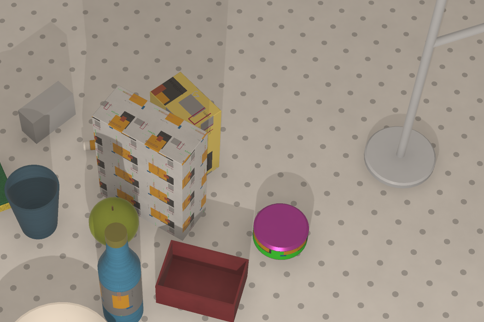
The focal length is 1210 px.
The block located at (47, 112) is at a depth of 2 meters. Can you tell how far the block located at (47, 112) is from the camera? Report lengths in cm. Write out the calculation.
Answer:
Depth ≈ 200.0 cm (given)
So the depth is 200.0 cm.
